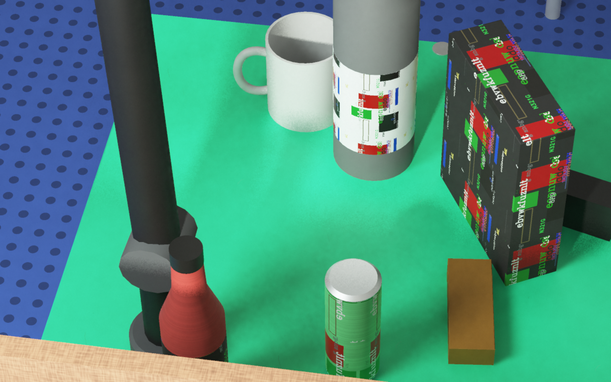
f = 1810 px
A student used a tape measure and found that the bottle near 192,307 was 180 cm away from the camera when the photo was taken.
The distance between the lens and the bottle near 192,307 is 180 cm.
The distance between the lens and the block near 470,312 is 200 cm.
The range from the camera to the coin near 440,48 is 234 cm.
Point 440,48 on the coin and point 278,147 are 27 cm apart.
